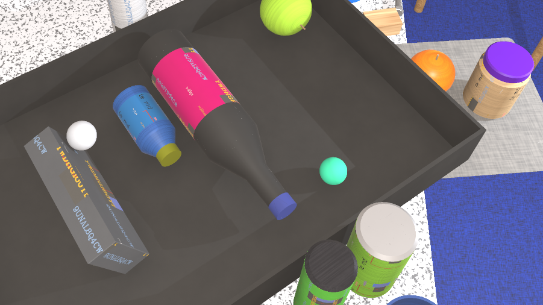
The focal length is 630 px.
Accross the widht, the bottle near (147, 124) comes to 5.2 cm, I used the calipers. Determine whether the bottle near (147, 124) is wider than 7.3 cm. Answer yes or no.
No
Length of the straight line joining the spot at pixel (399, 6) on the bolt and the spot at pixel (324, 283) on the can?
Around 53.5 cm
